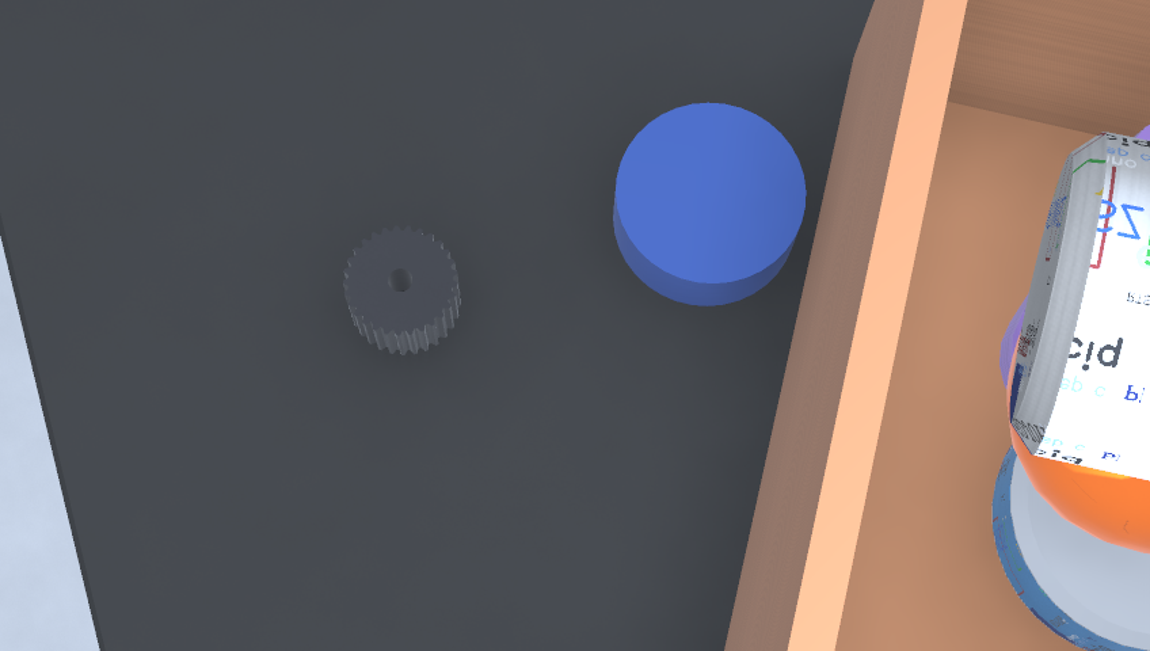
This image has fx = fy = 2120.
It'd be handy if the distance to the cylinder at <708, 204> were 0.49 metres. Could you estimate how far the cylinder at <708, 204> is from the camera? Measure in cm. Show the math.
Real size ≈ 5.8 cm
Endpoints: (617, 181), (800, 227)
Size in the image = √((800 - 617)² + (227 - 181)²) = 189 px
Distance = focal length × real size / size in the image = 2120 × 5.8 / 189 = 65.1 cm
